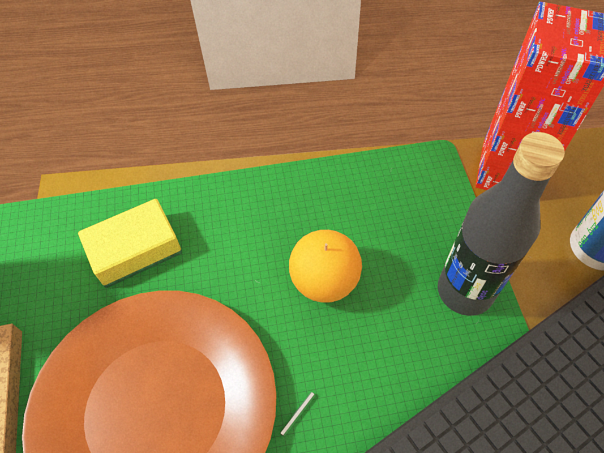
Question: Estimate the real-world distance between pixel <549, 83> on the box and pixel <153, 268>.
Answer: 432 mm

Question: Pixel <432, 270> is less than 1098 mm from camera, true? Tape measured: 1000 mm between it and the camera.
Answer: yes

